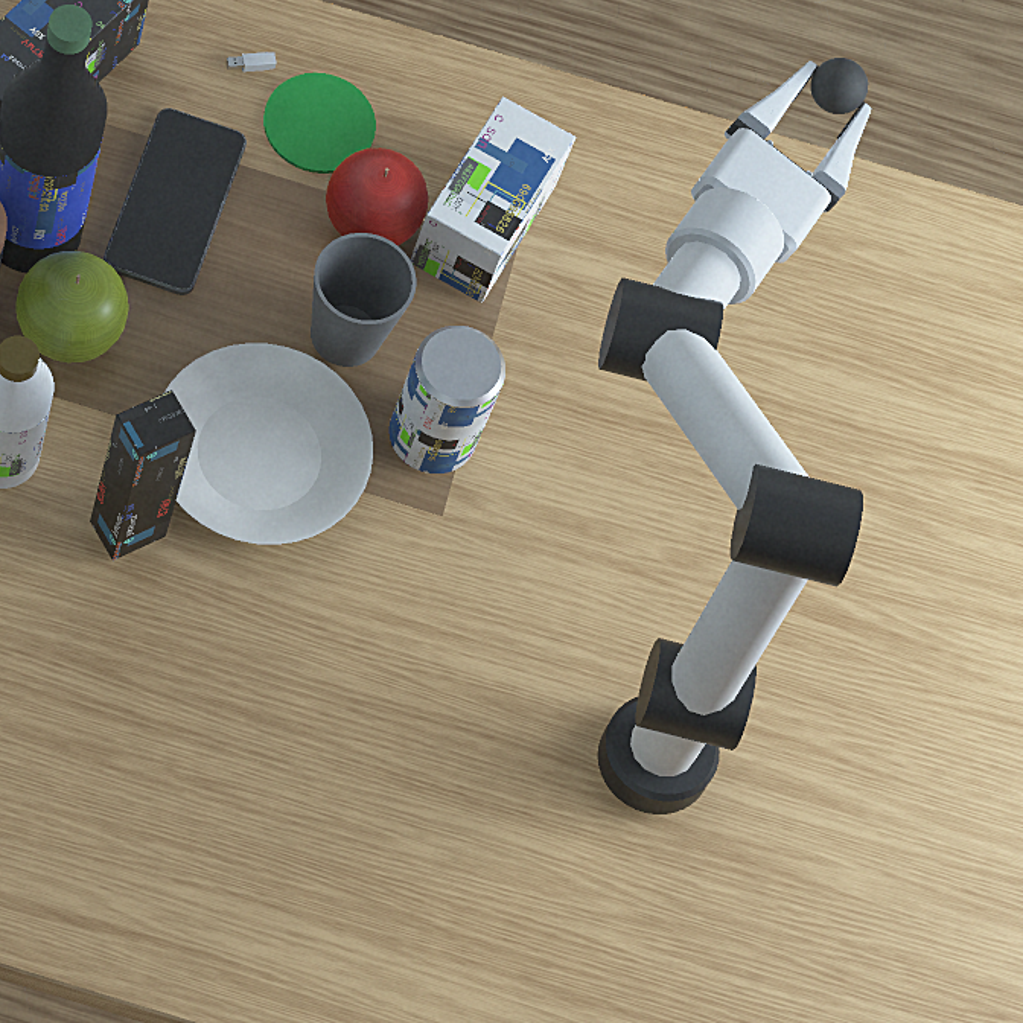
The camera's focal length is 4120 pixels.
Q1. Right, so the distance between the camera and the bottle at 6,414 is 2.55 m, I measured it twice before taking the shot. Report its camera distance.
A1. 2.55 m

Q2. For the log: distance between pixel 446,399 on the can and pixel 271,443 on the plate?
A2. approx. 0.14 m

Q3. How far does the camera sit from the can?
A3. approx. 2.58 m

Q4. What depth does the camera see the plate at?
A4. approx. 2.67 m

